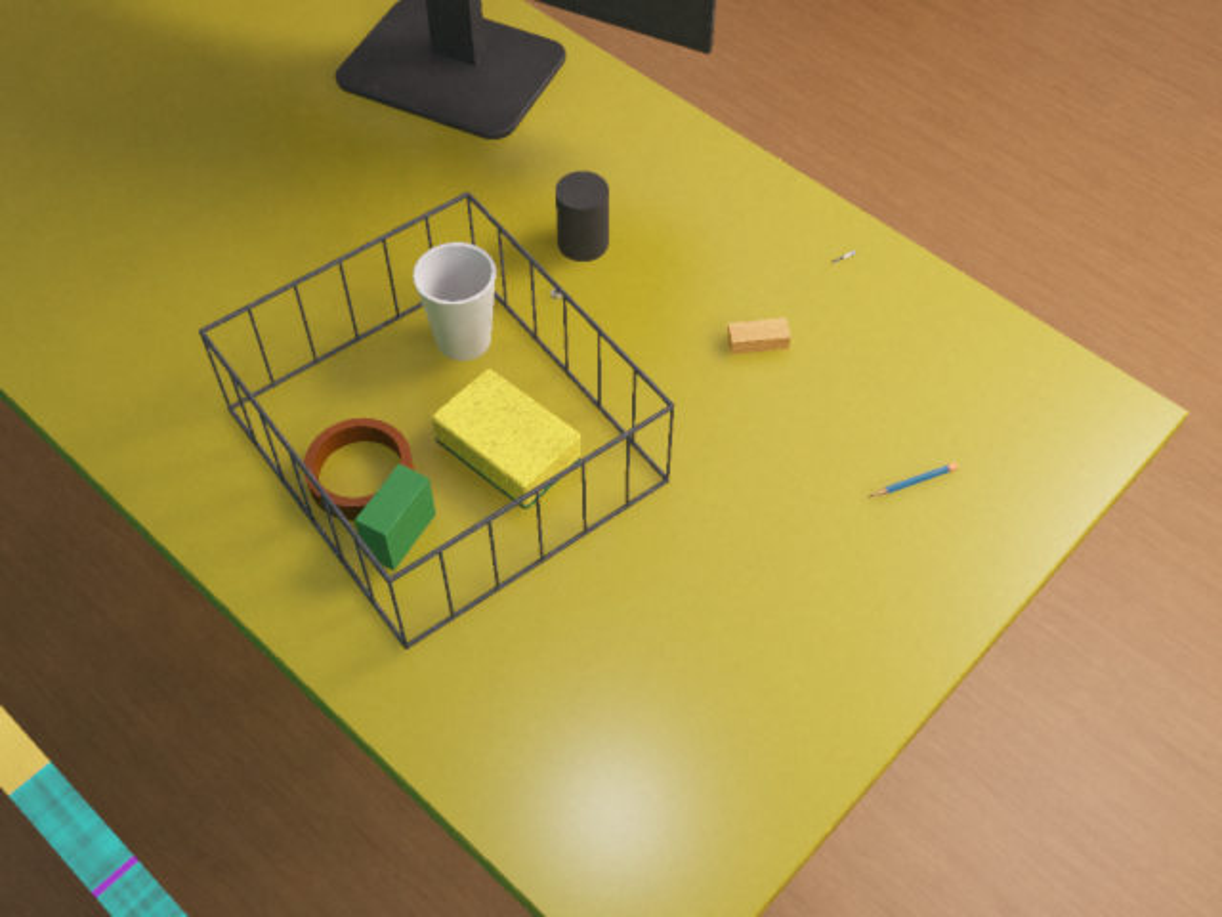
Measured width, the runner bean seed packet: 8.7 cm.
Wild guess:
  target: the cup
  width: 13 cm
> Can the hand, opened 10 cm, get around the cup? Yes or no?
Yes.
